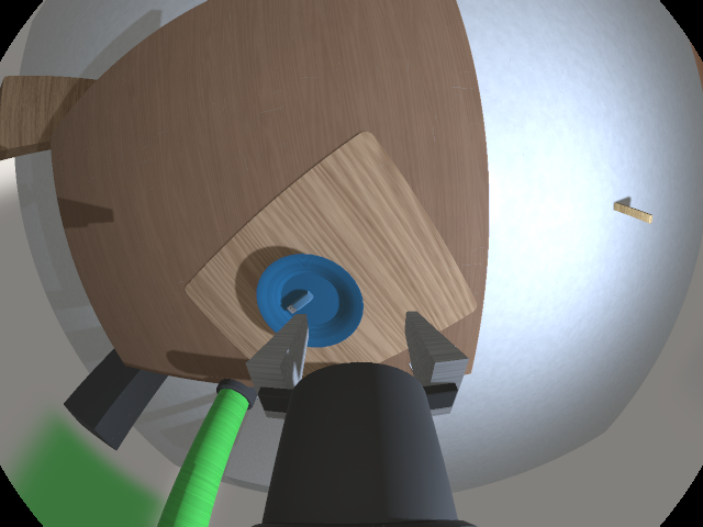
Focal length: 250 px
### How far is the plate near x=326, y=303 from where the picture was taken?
About 14.1 inches.

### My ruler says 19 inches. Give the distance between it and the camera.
19 inches.

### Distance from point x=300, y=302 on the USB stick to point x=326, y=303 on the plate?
About 2 inches.

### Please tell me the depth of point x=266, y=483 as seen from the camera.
About 54.1 inches.

